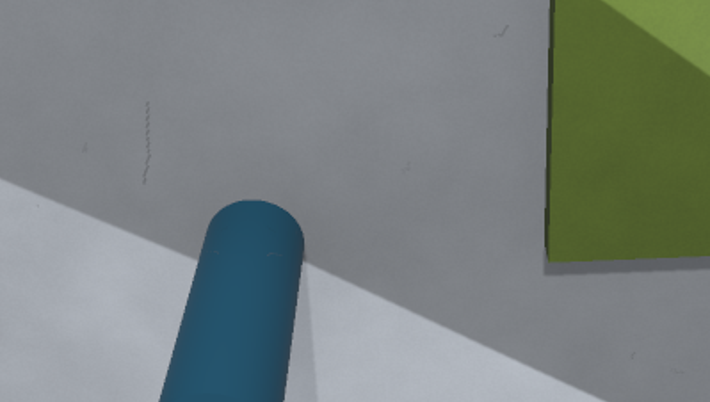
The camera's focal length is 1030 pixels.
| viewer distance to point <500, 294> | 11.7 inches |
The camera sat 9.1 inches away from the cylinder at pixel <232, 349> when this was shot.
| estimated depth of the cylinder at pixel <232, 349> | 9.1 inches |
